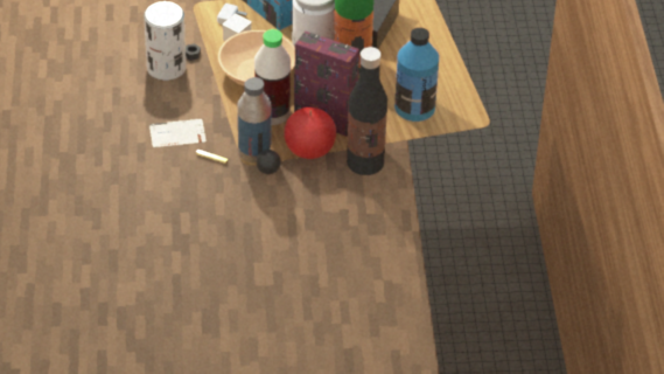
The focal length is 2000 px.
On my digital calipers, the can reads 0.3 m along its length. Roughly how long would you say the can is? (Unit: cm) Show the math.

True size = 30.0 cm, as given
There's nothing to calculate: the length is 30.0 cm.
